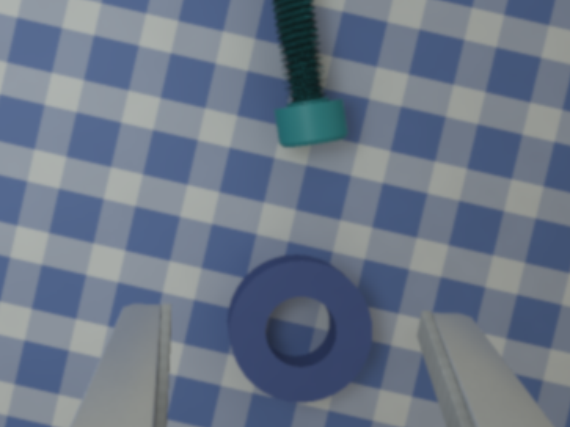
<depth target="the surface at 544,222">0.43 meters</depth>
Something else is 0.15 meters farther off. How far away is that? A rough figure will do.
Going by the figure you gave, it's 0.58 meters.
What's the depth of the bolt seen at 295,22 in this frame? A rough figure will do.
0.39 meters from the camera.
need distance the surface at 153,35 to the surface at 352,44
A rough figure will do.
I get 0.09 meters.
